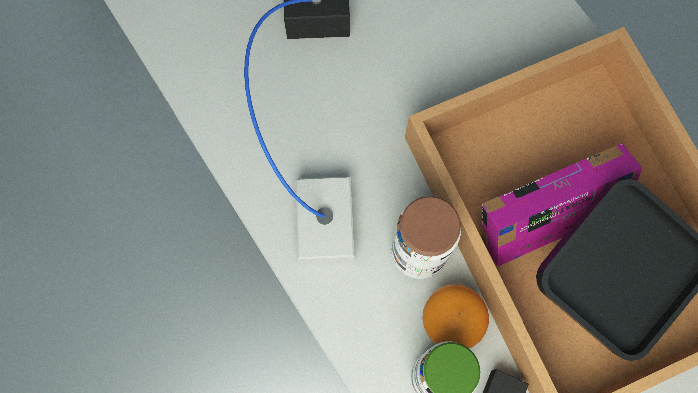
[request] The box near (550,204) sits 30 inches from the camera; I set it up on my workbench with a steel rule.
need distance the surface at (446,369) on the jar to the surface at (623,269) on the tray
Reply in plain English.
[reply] Straight line: 8.5 inches.
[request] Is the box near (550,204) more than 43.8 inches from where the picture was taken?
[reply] no
